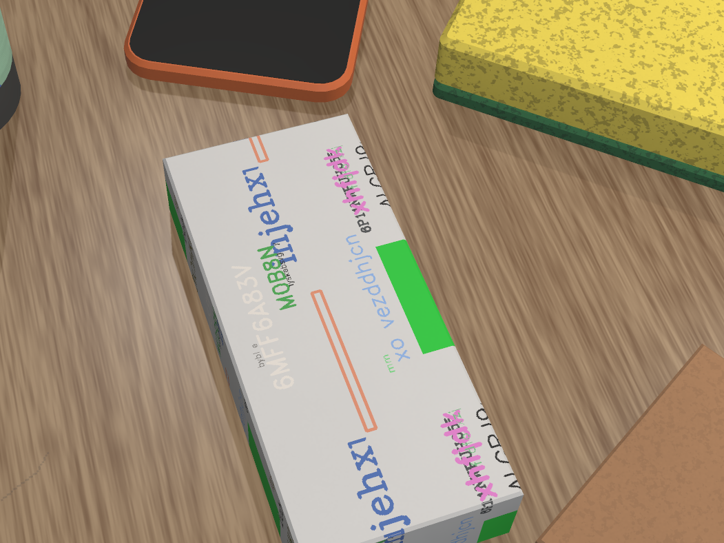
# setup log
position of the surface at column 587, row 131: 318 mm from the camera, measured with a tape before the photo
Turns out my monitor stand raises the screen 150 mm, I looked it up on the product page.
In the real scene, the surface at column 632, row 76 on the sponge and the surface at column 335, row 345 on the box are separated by 109 mm, point to point.
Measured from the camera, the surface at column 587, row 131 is 318 mm away.
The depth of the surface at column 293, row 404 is 251 mm.
